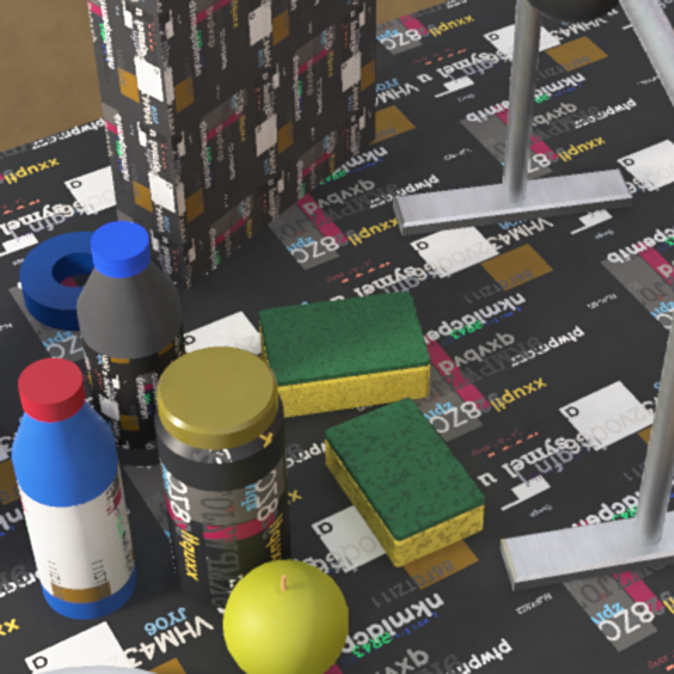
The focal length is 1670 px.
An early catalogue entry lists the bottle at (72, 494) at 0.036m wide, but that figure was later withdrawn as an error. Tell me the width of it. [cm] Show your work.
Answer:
Depth ≈ 83.3 cm
Endpoints: (21, 499), (120, 477)
Apparent size = sqrt((120 - 21)^2 + (499 - 477)^2) = 101 px
Physical size = depth * apparent size / focal length = 83.3 * 101 / 1670 = 5.0 cm
